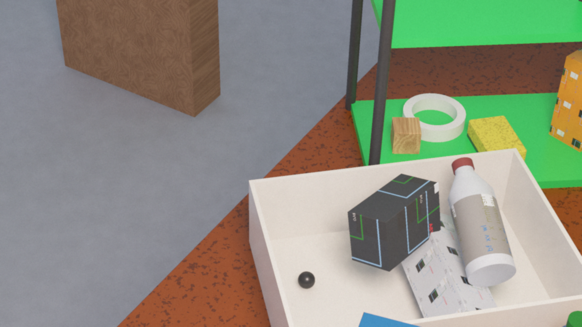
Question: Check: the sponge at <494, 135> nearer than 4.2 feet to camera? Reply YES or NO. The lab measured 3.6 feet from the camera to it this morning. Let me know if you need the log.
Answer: YES.

